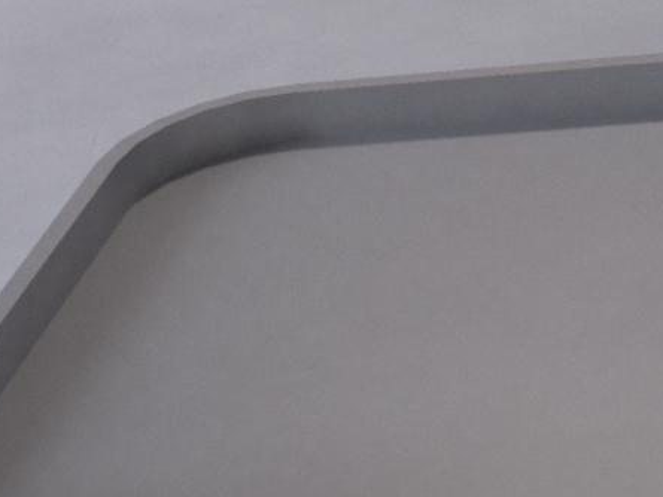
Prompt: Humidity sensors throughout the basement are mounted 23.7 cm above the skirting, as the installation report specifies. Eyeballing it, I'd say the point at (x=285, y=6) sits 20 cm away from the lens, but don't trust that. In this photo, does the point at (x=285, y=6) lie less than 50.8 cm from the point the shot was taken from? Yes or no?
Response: no

